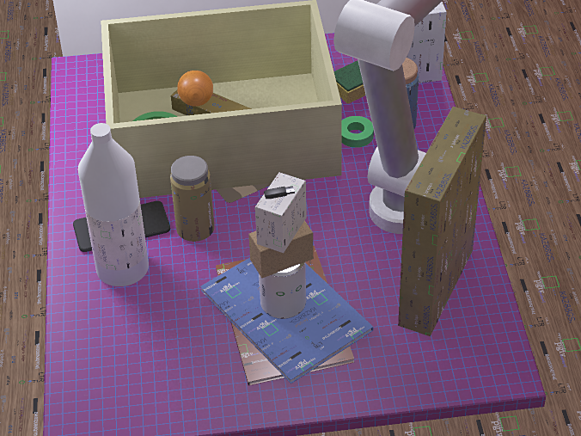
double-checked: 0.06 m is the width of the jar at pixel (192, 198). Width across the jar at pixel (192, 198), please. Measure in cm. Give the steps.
Physical span = 6.0 cm (given)
There's nothing to calculate: the width is 6.0 cm.
